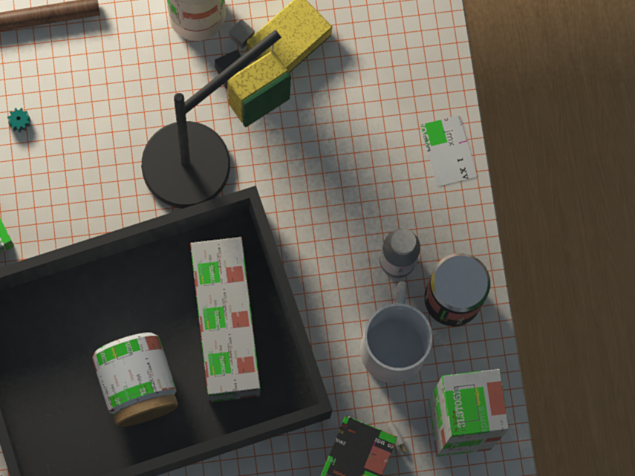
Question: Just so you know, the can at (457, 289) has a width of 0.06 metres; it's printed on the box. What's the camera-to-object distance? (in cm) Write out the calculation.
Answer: True size = 6.0 cm (from the question)
Opposite edges: (430, 278), (483, 301)
Size in pixels = sqrt((483 - 430)**2 + (301 - 278)**2) = 58 px
Focal length ~ 2180 px
Depth = focal length * true size / size in pixels = 2180 * 6.0 / 58 = 225.5 cm
